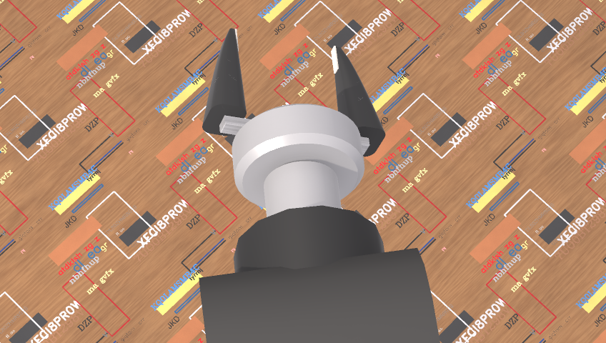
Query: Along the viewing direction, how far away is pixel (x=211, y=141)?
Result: 2094 mm
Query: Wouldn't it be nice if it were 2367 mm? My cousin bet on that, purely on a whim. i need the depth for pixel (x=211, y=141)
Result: 2094 mm
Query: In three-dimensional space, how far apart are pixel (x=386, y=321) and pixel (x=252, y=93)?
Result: 1212 mm
